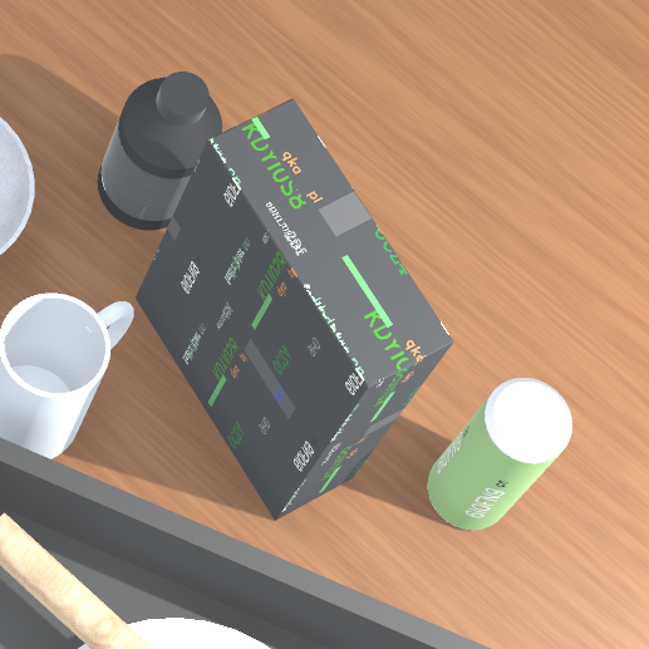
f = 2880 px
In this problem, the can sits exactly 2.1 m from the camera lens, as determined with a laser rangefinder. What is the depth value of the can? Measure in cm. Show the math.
Depth = 210.0 cm (given)
So the depth is 210.0 cm.
